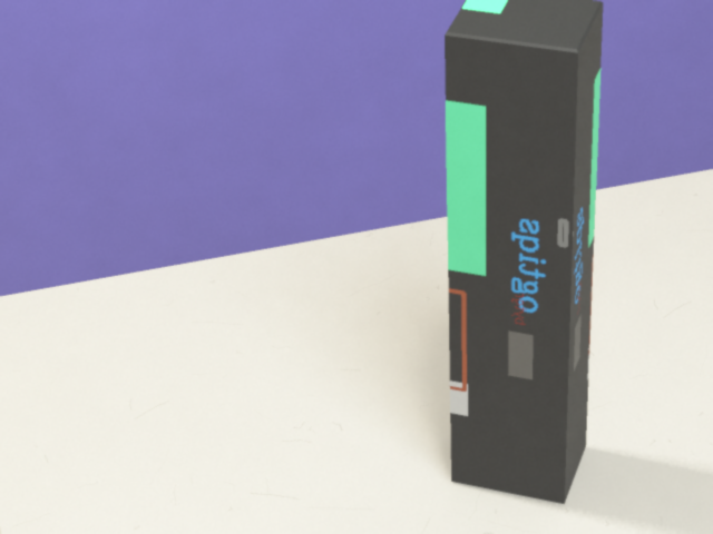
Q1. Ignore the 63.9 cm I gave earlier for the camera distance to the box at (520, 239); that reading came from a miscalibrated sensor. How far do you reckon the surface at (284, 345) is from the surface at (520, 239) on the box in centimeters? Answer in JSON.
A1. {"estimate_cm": 17.3}

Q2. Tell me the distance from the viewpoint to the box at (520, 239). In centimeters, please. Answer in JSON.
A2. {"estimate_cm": 65.1}

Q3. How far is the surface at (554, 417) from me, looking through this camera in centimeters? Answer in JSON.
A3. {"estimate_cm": 69.2}

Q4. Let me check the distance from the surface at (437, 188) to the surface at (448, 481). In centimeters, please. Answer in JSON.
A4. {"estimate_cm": 50.8}

